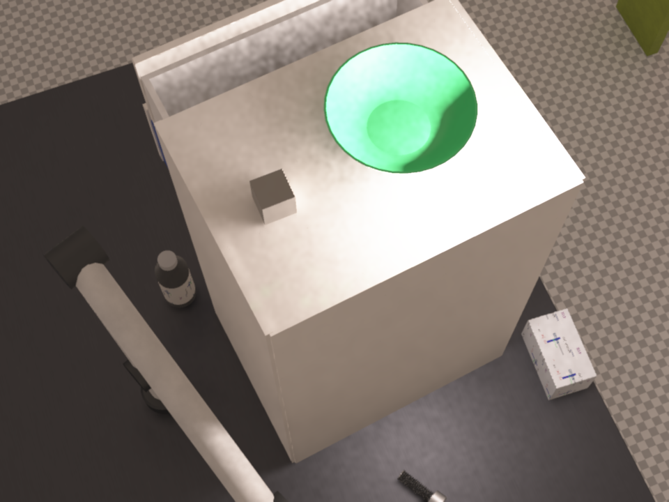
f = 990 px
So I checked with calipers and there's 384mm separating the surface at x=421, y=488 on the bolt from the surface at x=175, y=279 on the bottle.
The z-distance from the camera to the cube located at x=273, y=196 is 790mm.
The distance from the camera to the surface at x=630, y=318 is 1995mm.
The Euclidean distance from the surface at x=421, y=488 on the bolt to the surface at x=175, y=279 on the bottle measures 384mm.
